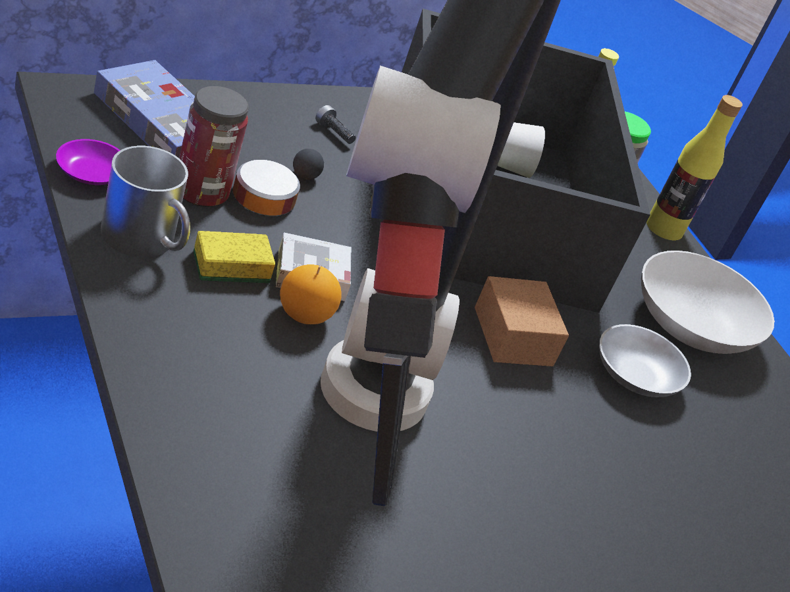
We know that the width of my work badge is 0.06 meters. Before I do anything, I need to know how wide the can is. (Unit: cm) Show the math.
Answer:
Distance from the camera ≈ 160.3 cm
Edges: (235, 180), (297, 196)
Span in pixels = √((297 − 235)² + (196 − 180)²) = 64 px
Focal length ≈ 1230 px
True span = distance from the camera × span in pixels ÷ focal length = 160.3 × 64 ÷ 1230 = 8.3 cm
